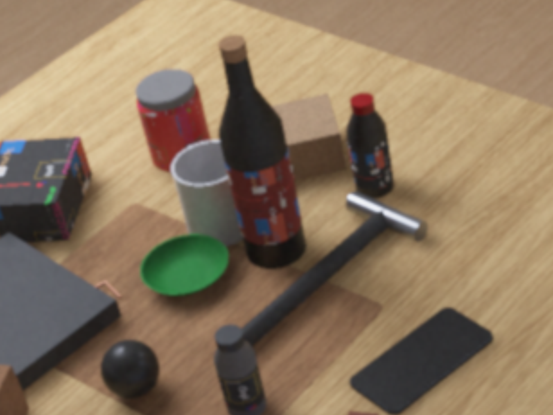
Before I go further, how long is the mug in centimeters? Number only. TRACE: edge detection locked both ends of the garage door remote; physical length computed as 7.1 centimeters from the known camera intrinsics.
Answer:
12
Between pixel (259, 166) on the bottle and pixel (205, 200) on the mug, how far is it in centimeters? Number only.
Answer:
13
